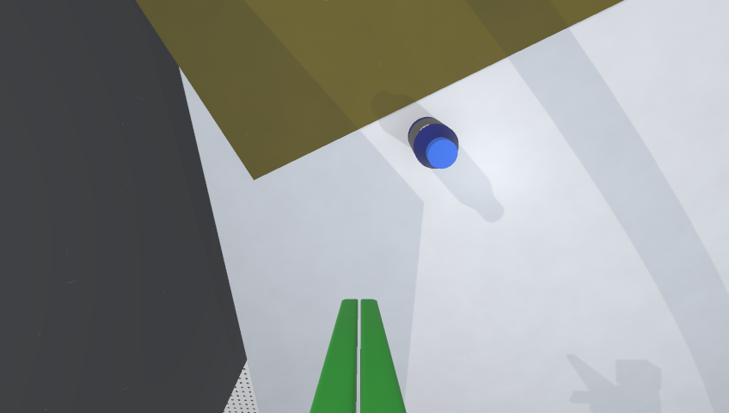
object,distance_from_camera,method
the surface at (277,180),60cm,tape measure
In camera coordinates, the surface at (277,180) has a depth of 60cm.
